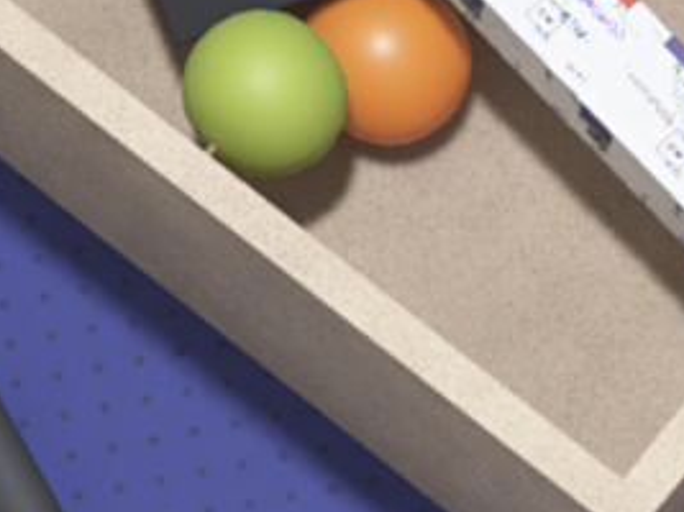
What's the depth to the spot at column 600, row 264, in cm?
127
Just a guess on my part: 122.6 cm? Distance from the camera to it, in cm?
127
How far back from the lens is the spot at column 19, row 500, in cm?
123.5
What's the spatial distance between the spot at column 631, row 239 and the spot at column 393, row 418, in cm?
16.5
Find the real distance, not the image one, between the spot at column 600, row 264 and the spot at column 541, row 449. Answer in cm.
24.7
